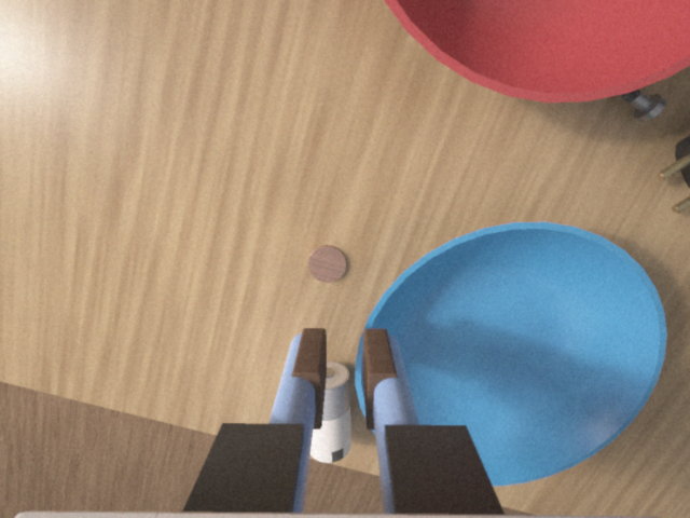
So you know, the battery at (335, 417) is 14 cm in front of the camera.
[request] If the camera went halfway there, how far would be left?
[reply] 7 cm
